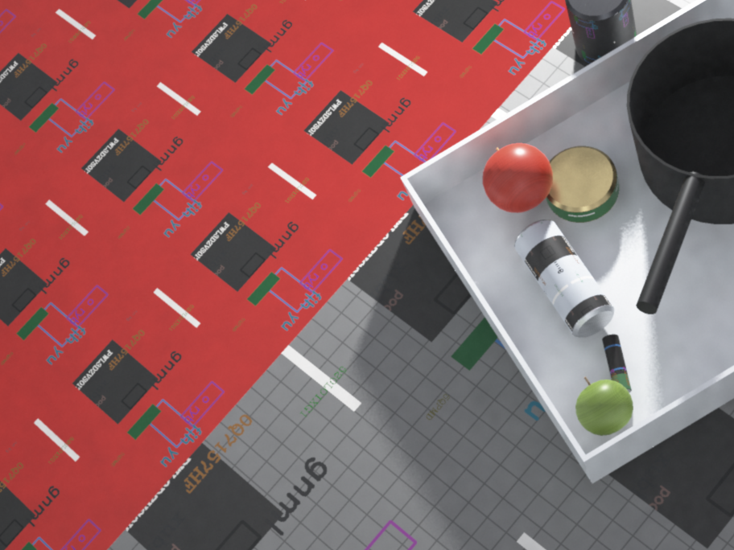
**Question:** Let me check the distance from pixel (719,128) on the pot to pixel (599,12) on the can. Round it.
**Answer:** 0.2 m

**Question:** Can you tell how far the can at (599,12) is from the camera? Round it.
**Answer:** 1.8 m

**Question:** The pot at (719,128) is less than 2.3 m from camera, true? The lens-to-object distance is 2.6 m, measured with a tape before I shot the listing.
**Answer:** no

